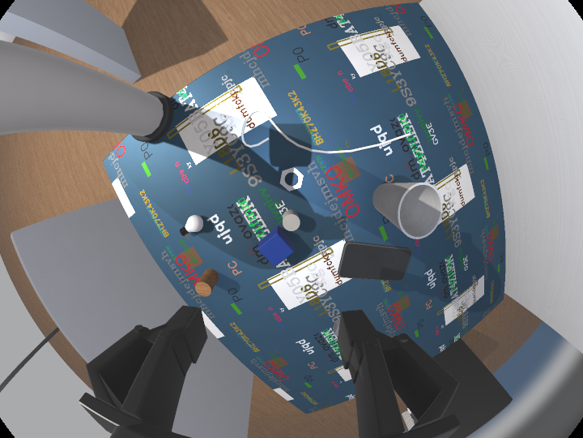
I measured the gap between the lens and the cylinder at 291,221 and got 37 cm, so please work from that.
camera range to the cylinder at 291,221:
37 cm
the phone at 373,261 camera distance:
42.7 cm
